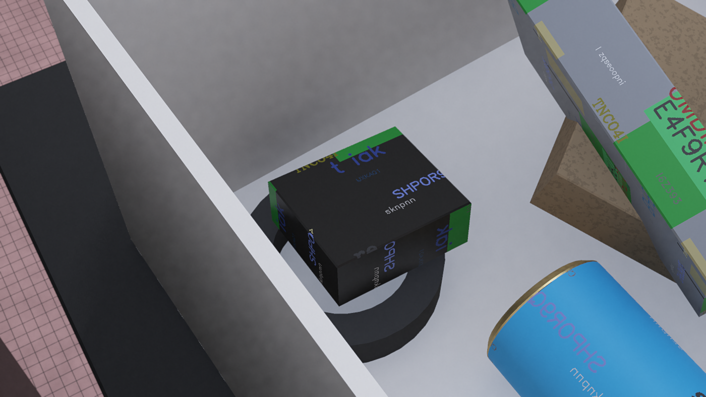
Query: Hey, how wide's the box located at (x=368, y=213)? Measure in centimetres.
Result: 8.8
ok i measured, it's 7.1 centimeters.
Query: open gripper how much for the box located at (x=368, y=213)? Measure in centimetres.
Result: 7.1
